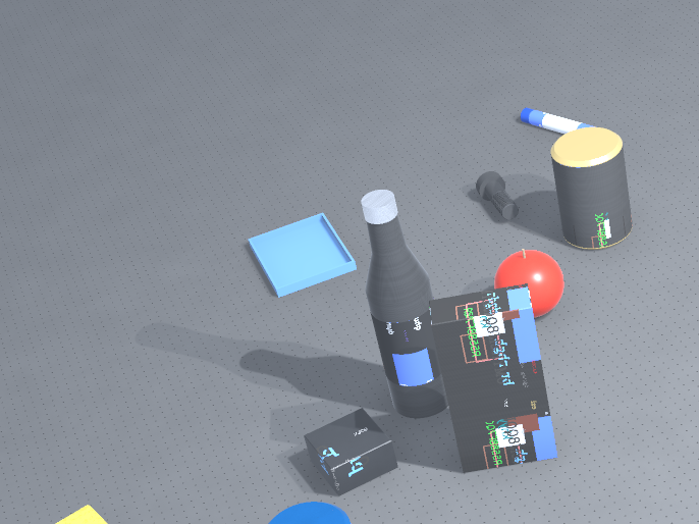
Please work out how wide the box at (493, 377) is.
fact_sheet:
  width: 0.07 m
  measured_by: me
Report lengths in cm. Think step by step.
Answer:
Physical size = 7.0 cm (as stated)
Answer: 7.0 cm
